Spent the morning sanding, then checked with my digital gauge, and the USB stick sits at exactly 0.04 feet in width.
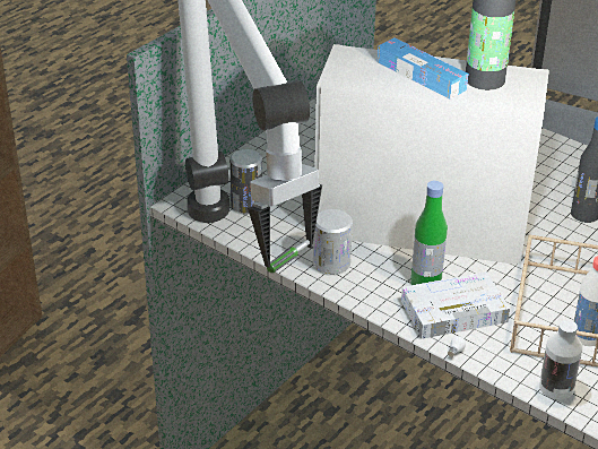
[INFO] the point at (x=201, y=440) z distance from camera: 10.3 feet
